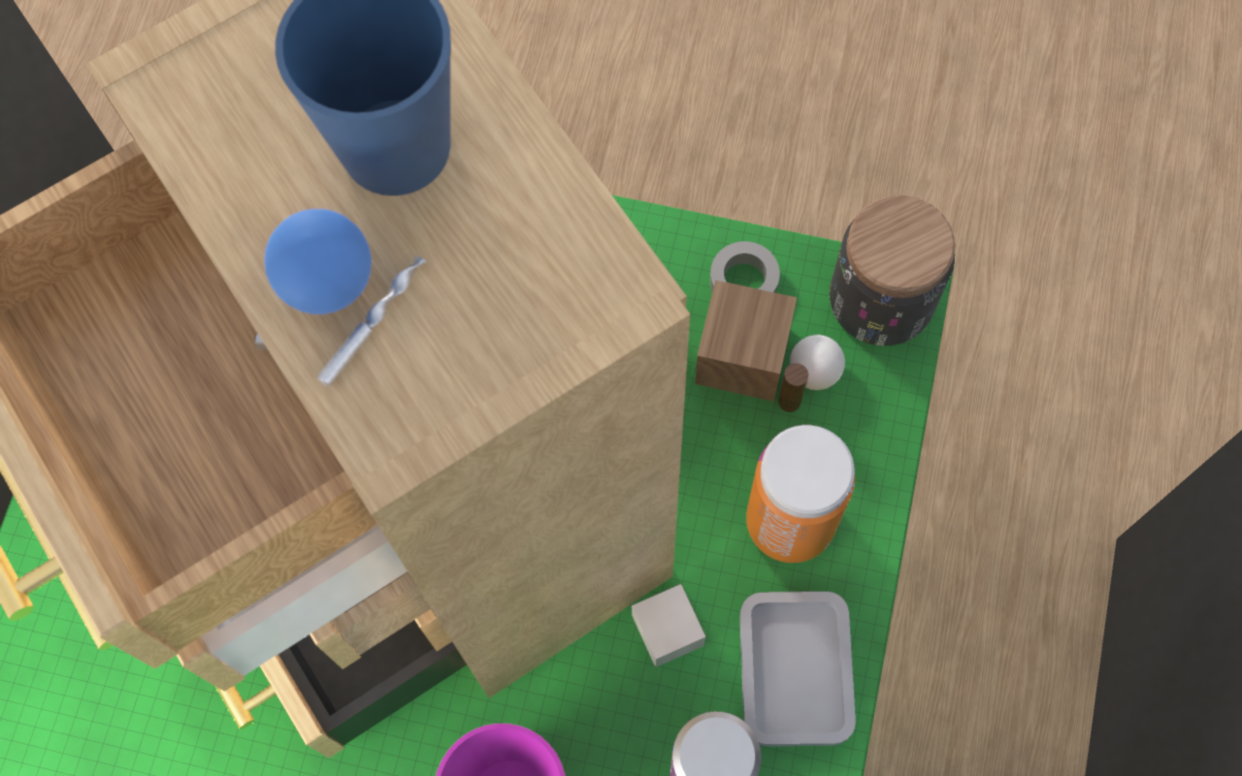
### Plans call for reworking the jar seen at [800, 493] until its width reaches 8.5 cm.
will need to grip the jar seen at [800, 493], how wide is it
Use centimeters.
6 cm

